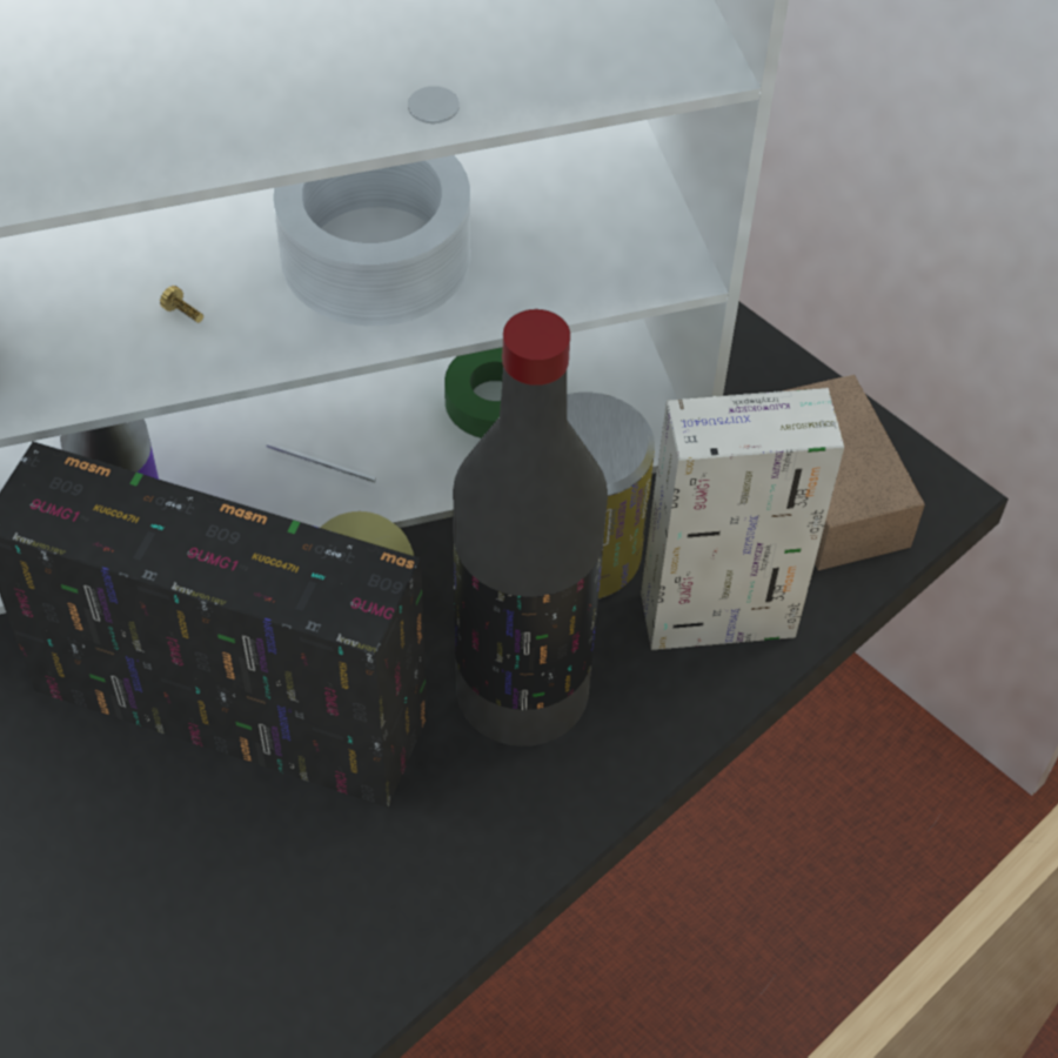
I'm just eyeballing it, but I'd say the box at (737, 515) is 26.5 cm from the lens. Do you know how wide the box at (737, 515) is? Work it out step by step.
Depth: about 100.3 cm
Edge pixels: (653, 507), (822, 529)
Size in pixels = sqrt((822 - 653)^2 + (529 - 507)^2) = 170 px
Focal length: about 1880 px
Actual size = depth * size in pixels / focal length = 100.3 * 170 / 1880 = 9.1 cm
